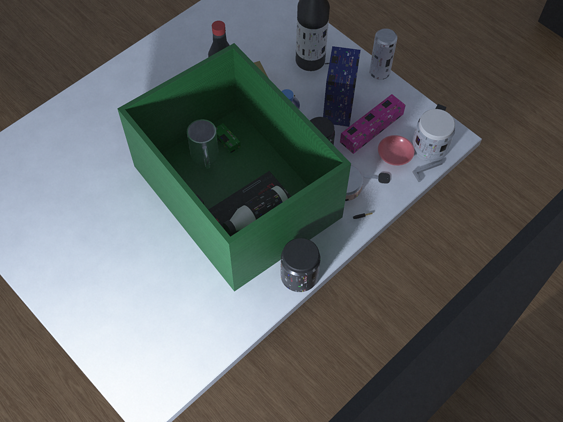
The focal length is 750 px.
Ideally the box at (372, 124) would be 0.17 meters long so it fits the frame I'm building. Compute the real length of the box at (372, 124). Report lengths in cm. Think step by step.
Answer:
Depth ≈ 178.6 cm
Endpoints: (344, 146), (400, 101)
Apparent span = sqrt((400 - 344)^2 + (146 - 101)^2) = 72 px
Physical span = depth * apparent span / focal length = 178.6 * 72 / 750 = 17.1 cm
